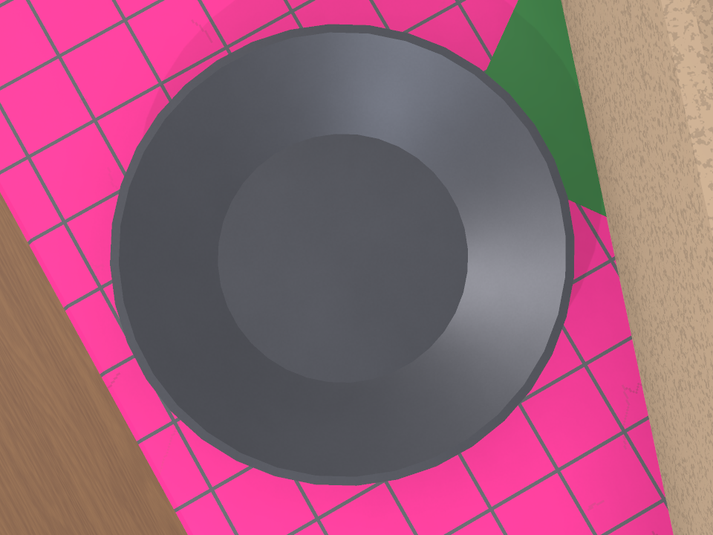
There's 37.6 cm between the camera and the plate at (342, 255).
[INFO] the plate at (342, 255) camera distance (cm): 37.6
